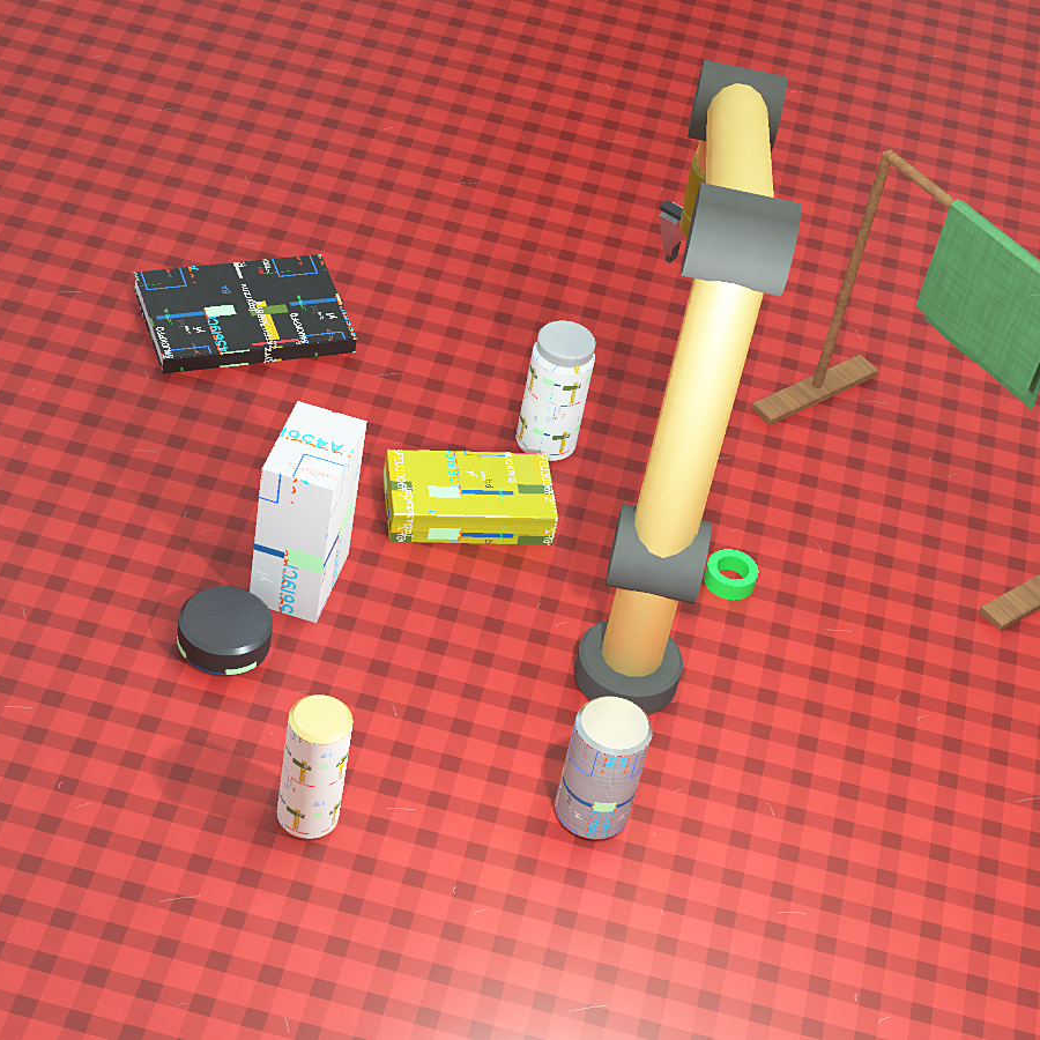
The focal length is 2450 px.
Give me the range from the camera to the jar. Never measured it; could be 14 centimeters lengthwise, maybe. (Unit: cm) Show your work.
Physical span ≈ 13.9 cm
Endpoints: (543, 453), (570, 322)
Apparent span = √((570 - 543)² + (453 - 322)²) = 134 px
Distance = focal length × physical span / apparent span = 2450 × 13.9 / 134 = 254.1 cm
